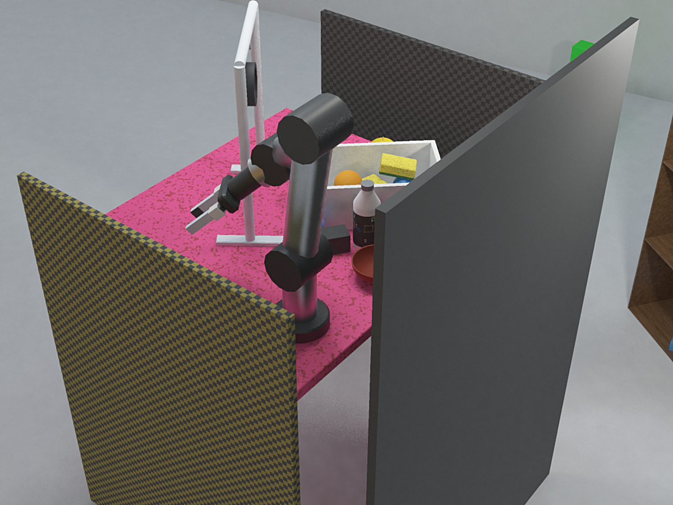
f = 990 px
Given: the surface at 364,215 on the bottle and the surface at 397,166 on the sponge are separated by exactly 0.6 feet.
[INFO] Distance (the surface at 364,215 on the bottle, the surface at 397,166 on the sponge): 0.6 feet
